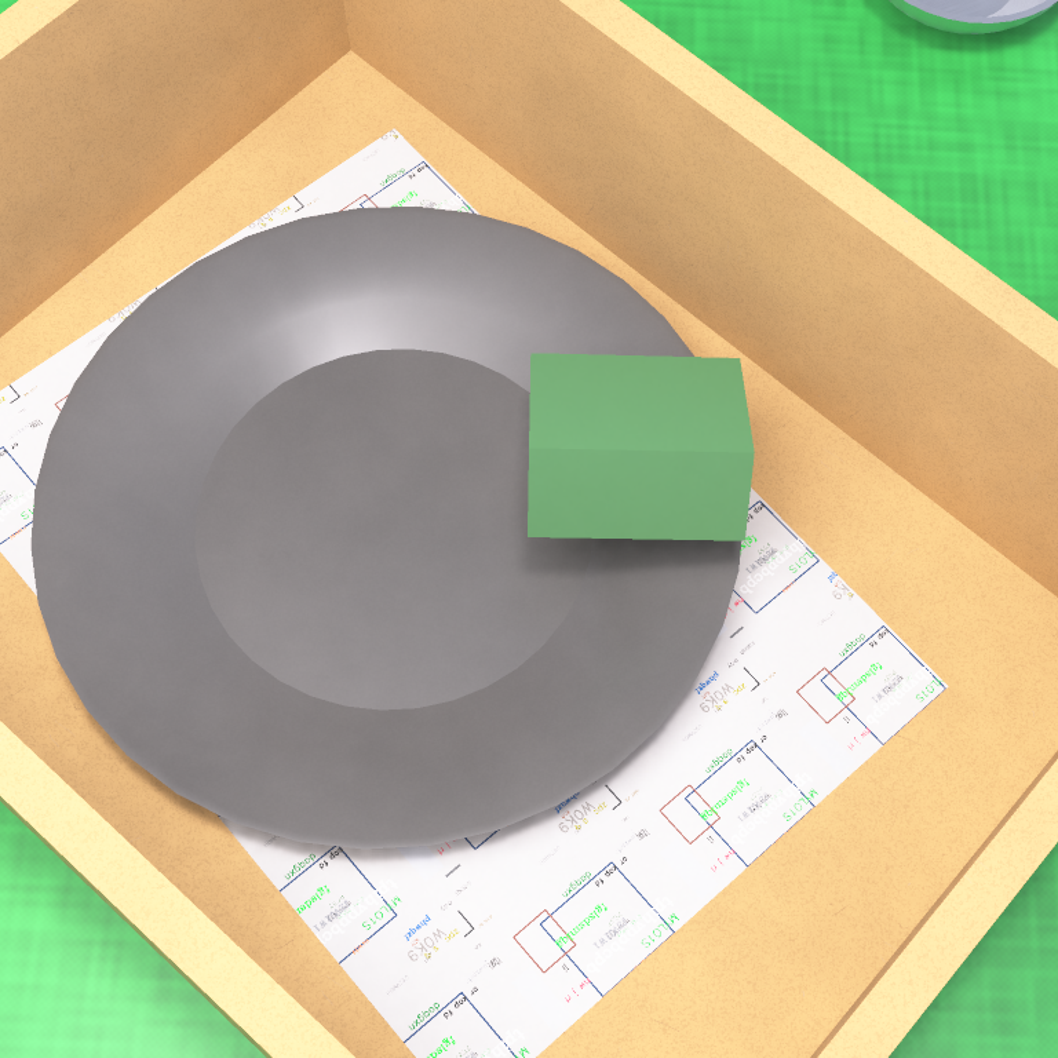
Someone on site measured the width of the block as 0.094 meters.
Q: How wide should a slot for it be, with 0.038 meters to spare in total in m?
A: 0.132 meters
